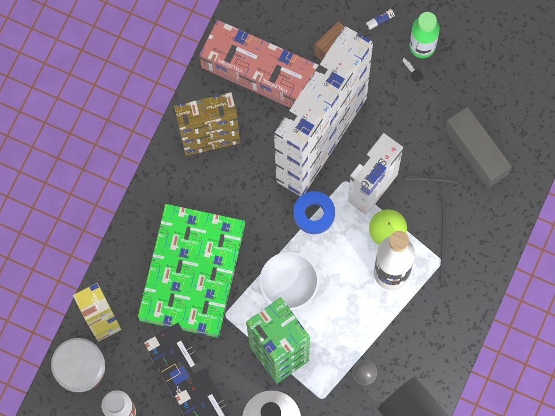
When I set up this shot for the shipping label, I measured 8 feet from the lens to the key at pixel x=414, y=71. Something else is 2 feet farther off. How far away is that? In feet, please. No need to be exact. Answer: Going by the figure you gave, it's 10 feet.
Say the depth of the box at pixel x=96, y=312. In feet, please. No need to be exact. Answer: The distance between the lens and the box at pixel x=96, y=312 is 7 feet.
